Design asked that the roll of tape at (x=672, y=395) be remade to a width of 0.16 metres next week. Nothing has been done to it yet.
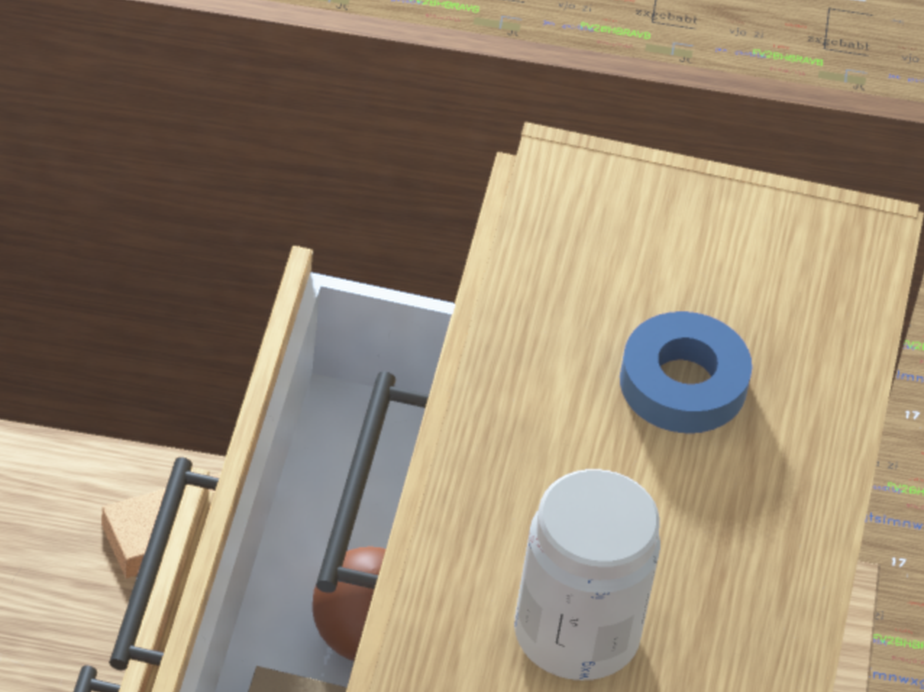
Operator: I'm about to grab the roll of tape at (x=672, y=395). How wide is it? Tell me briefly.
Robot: Something like 0.07 metres.
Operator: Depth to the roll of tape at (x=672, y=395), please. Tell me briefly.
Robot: About 2.09 metres from the camera.
